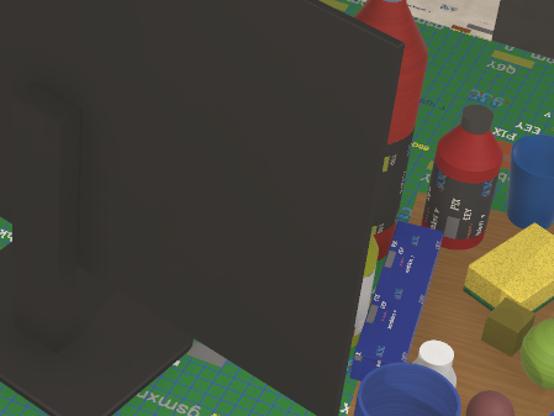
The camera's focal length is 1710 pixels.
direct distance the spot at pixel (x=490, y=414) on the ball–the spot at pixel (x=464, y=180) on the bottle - 0.26 m
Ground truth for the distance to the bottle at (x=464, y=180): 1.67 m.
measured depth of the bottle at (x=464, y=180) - 1.67 m
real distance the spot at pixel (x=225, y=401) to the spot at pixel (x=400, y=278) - 0.22 m
